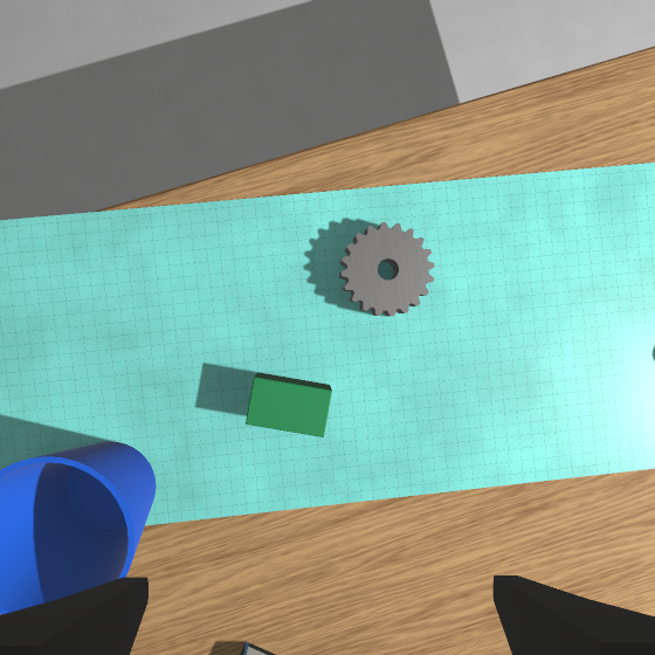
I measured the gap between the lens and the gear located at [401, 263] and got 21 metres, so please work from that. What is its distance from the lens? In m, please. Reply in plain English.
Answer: Roughly 0.359 metres. The 21 metres figure must have the wrong number or unit.
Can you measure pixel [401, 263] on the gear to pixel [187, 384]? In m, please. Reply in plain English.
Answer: Around 0.162 metres, point to point.
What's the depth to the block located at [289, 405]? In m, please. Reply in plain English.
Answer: Approximately 0.348 metres.
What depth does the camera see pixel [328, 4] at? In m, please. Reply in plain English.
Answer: Roughly 1.11 metres from the viewpoint.
